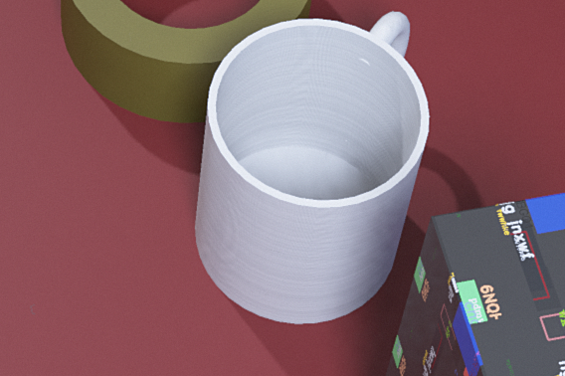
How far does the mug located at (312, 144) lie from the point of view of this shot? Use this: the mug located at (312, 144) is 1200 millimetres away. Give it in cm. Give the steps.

Distance from the camera = 120.0 cm, as given
So the depth is 120.0 cm.
